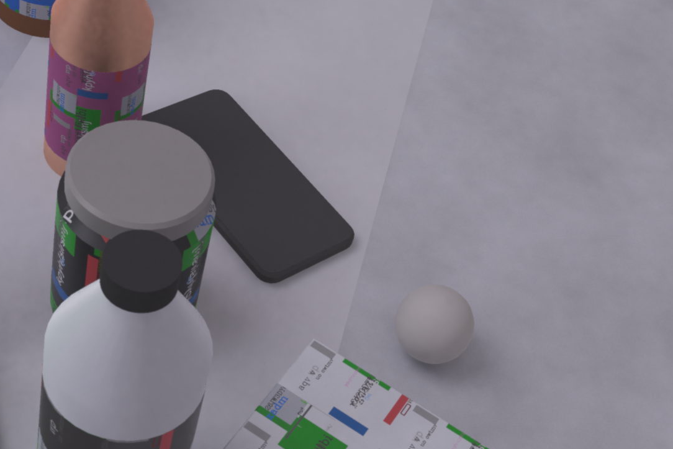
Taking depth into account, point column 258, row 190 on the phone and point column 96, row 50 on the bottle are 5 inches apart.
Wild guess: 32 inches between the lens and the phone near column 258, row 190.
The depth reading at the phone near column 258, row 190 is 29 inches.
